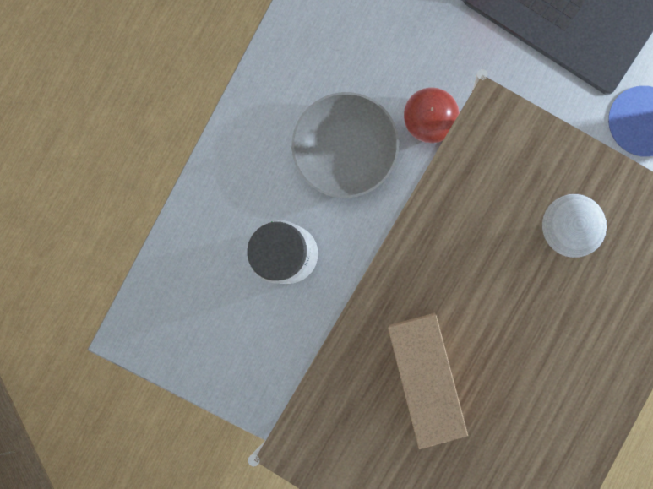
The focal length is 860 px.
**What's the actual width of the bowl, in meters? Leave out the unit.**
0.135

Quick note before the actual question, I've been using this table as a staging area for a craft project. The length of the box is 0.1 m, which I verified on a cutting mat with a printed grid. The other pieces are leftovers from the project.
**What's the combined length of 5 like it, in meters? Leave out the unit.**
0.5

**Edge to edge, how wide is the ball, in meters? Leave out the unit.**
0.053

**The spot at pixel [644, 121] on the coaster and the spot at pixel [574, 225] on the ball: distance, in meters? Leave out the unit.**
0.401

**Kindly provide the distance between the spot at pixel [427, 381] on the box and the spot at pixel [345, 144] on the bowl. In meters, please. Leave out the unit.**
0.433

